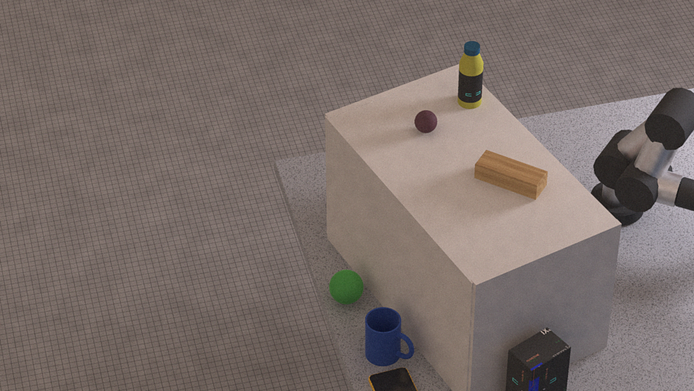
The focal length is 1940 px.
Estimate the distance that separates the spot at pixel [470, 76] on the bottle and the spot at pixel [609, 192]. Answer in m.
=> approx. 0.44 m
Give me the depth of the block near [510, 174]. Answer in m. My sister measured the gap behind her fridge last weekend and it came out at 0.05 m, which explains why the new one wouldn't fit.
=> approx. 3.49 m
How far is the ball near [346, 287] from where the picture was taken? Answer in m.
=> approx. 3.7 m
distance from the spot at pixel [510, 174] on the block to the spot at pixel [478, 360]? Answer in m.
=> approx. 0.34 m
